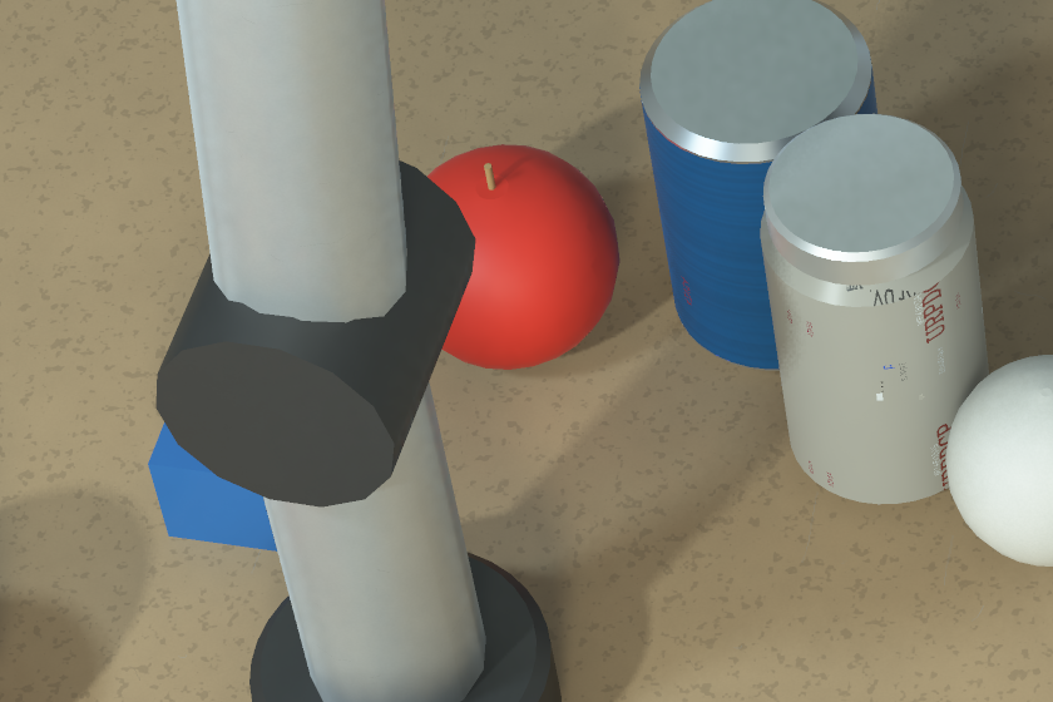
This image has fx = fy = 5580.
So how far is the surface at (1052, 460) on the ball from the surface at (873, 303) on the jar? Straight-line distance, the surface at (1052, 460) on the ball to the surface at (873, 303) on the jar: 0.07m.
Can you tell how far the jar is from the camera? Along the camera's viewing axis, the jar is 1.71m out.
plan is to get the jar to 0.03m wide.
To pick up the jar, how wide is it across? The span of the jar from edge to edge is 0.07m.
